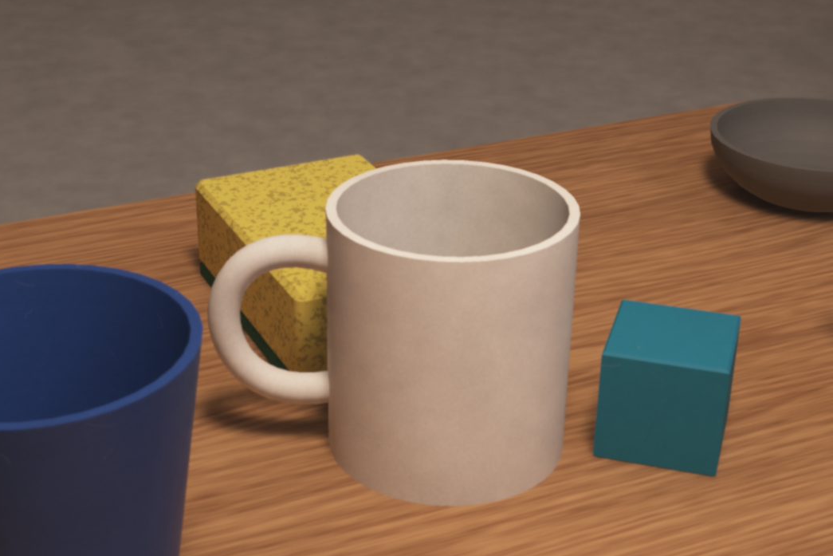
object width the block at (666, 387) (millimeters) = 39
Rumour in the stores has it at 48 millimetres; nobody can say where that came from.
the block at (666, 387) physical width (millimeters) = 39
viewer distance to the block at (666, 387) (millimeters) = 443
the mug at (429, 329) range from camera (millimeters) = 413
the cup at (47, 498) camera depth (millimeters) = 329
